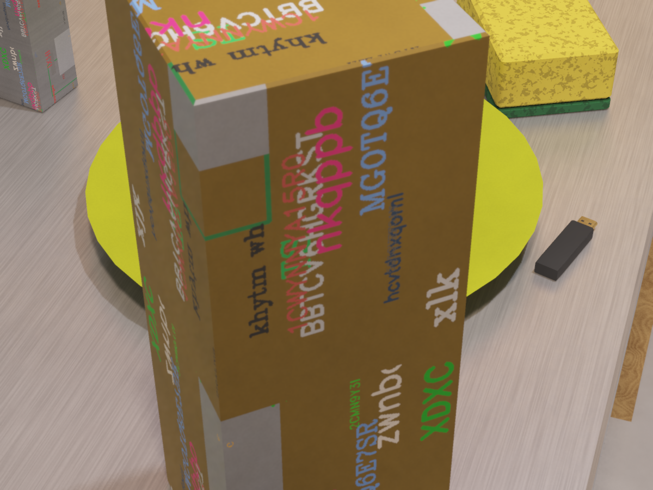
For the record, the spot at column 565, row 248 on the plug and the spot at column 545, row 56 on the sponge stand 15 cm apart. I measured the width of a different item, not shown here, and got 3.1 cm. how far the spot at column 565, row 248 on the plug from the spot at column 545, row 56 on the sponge 15 cm.
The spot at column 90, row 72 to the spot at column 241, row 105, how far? 54.1 cm.
